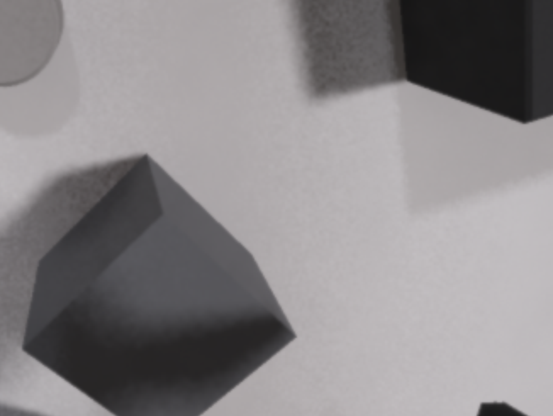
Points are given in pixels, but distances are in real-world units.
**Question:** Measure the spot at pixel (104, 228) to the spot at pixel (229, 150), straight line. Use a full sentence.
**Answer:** The segment joining the spot at pixel (104, 228) and the spot at pixel (229, 150) has a length of 3.9 centimetres.

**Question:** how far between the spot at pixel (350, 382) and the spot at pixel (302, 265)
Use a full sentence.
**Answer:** Measured point to point, the spot at pixel (350, 382) and the spot at pixel (302, 265) are 4.6 centimetres apart.

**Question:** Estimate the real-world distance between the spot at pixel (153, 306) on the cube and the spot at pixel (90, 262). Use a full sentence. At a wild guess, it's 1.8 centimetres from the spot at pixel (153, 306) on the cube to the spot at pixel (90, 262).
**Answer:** Measured point to point, the spot at pixel (153, 306) on the cube and the spot at pixel (90, 262) are 1.6 centimetres apart.

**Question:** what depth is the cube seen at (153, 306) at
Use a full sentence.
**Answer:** The z-distance from the camera to the cube seen at (153, 306) is 11.4 centimetres.

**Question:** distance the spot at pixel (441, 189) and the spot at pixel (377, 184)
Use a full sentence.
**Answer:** Between the spot at pixel (441, 189) and the spot at pixel (377, 184), the distance is 1.8 centimetres.

